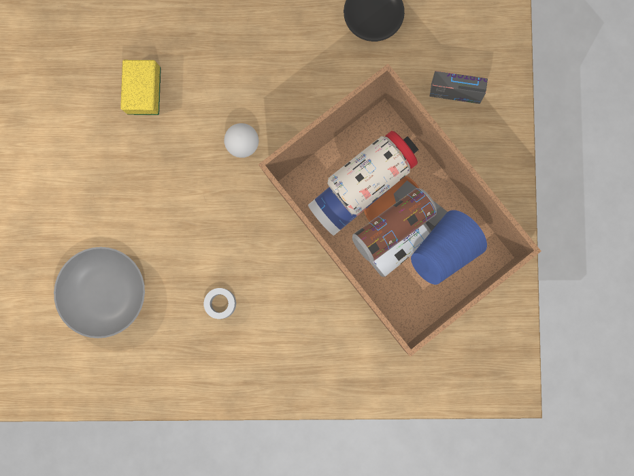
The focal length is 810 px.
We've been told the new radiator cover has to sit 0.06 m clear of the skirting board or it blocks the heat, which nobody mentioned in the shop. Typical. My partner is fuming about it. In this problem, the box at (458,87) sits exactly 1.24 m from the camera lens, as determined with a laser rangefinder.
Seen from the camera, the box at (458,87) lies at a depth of 1.24 m.
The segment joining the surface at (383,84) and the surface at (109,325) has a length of 0.57 m.
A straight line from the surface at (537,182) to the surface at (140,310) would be 1.13 m long.
